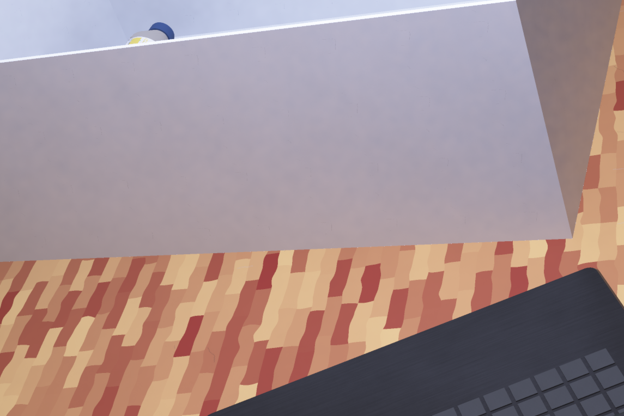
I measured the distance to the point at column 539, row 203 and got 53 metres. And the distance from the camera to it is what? 53 metres can't be right. It looks like about 0.975 metres.
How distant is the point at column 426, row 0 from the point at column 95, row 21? 0.39 metres.
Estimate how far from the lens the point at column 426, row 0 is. 1.353 metres.
